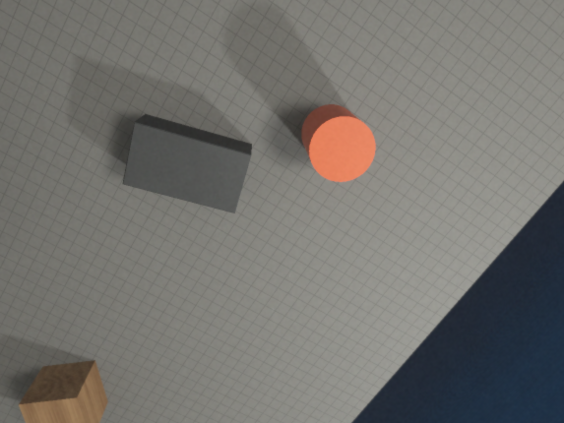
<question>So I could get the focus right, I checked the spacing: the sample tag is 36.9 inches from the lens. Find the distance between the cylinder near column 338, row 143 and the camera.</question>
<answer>About 14.2 inches</answer>
